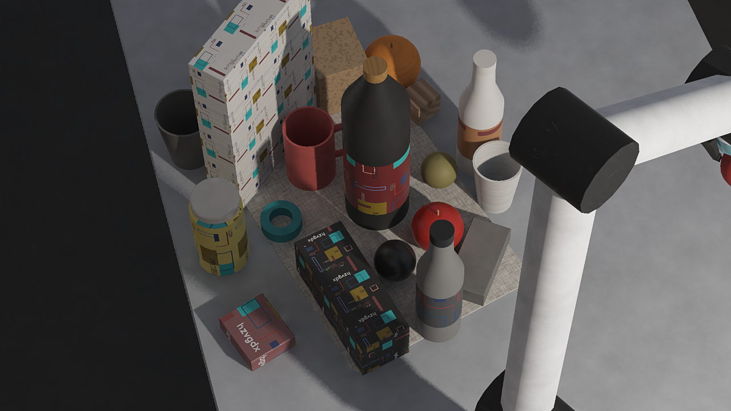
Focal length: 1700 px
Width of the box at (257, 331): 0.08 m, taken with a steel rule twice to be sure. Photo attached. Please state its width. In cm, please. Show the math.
True size ≈ 8.0 cm (given)
So the width is 8.0 cm.
